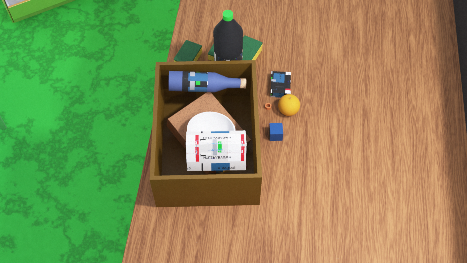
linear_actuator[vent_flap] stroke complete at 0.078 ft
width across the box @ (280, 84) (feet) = 0.2
